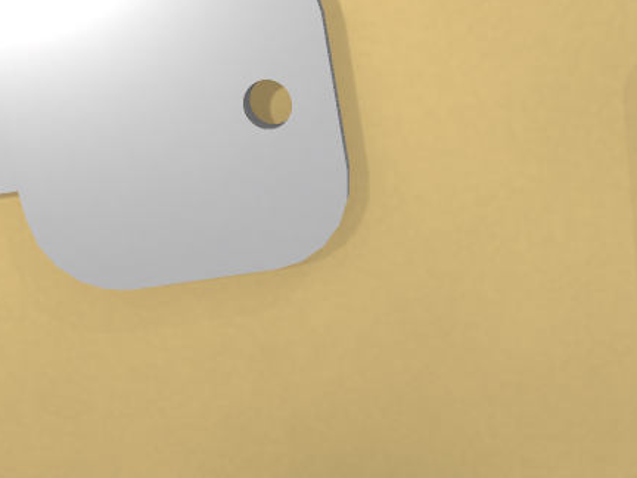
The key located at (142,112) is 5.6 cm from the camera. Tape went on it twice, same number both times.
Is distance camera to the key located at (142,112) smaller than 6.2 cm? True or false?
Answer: True
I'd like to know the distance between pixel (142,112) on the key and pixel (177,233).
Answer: Straight-line distance, pixel (142,112) on the key to pixel (177,233): 0.8 cm.
